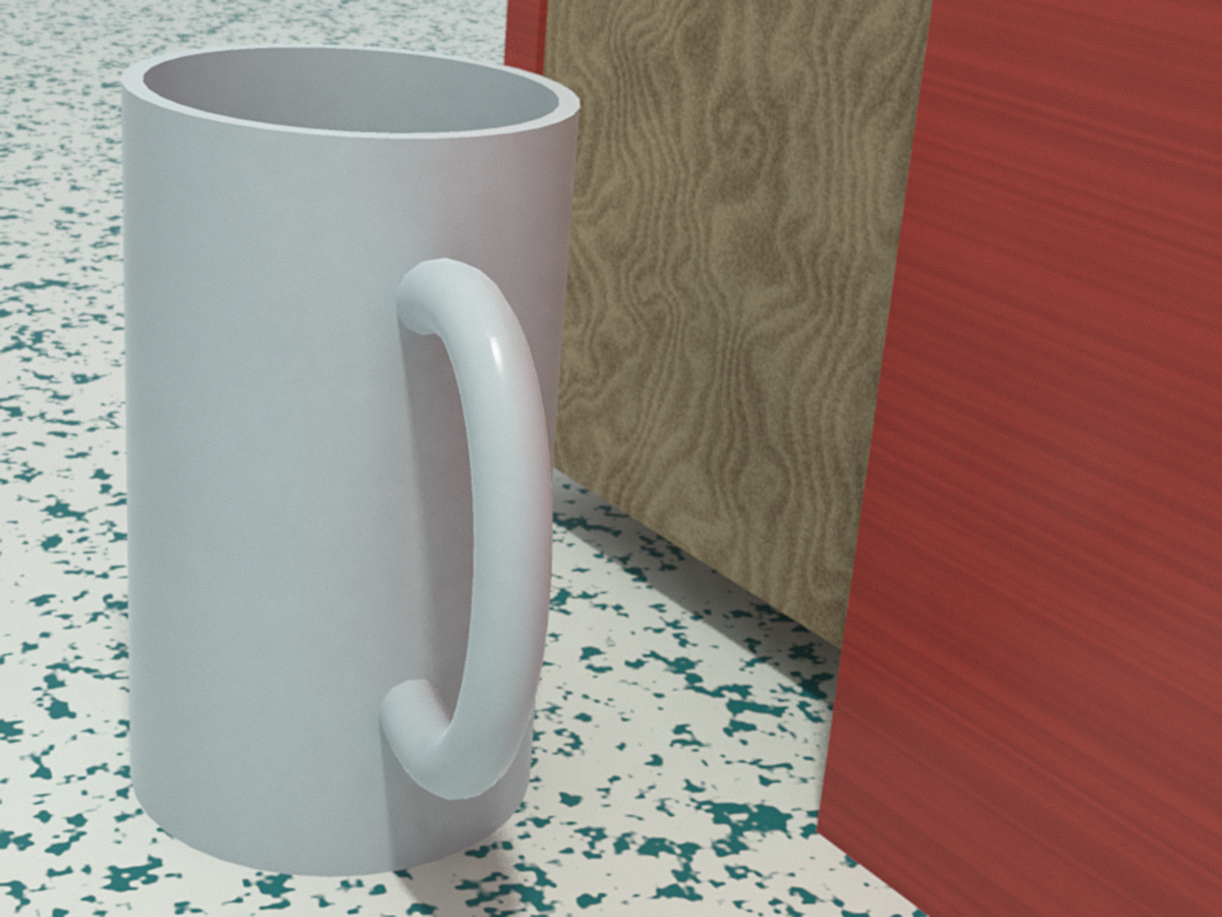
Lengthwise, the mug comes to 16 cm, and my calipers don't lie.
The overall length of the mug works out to 16 cm.
